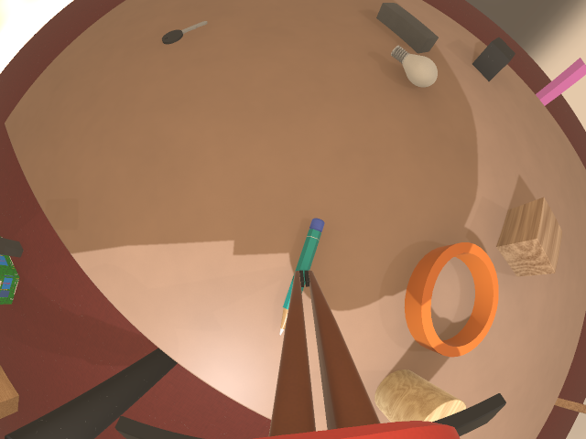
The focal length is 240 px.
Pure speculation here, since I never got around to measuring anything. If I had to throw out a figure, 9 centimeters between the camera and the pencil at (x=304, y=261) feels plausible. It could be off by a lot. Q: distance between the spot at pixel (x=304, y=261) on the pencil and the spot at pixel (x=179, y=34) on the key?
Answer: About 29.4 centimeters.
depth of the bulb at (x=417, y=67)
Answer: About 19.4 centimeters.
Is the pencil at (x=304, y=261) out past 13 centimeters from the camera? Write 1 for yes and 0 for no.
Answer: 1
